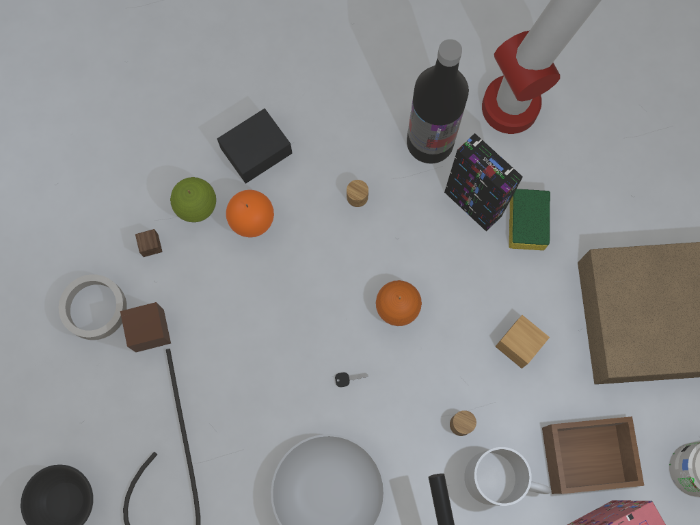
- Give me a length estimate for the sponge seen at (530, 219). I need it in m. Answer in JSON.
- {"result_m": 0.09}
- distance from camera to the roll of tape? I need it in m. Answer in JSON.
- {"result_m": 1.34}
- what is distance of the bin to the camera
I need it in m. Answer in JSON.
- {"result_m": 1.29}
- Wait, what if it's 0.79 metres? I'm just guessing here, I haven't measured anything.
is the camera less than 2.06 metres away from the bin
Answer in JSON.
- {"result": true}
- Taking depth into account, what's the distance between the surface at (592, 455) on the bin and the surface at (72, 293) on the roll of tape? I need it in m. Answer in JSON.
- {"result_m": 0.81}
